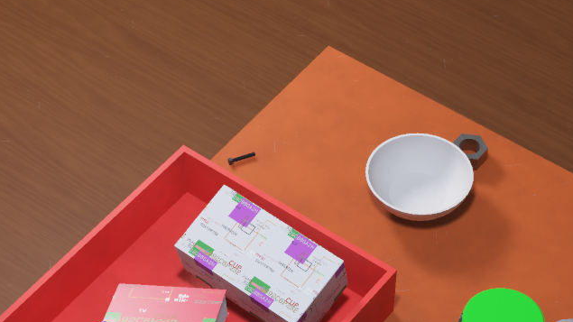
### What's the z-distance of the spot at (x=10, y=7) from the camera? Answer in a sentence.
The z-distance from the camera to the spot at (x=10, y=7) is 3.07 m.

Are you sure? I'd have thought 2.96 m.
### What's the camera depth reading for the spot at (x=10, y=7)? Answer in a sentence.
The distance from the camera to the spot at (x=10, y=7) is 3.07 m.

